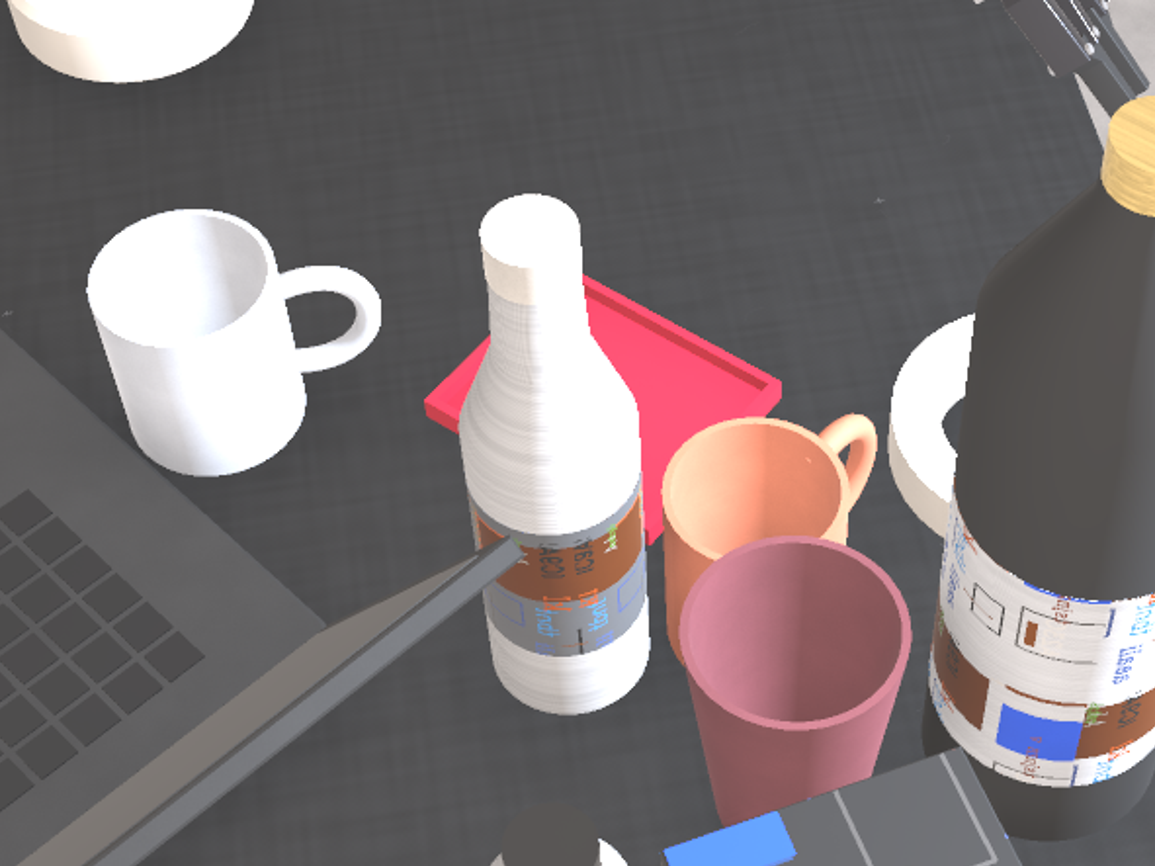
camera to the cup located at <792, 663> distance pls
Close to 825 millimetres.
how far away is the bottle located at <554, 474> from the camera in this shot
About 750 millimetres.
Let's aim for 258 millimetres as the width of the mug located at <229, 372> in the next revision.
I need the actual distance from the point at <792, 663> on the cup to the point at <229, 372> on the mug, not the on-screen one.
About 247 millimetres, straight-line.
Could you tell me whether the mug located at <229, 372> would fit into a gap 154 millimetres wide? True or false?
true
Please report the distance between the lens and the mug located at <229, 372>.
The mug located at <229, 372> sits about 884 millimetres away.
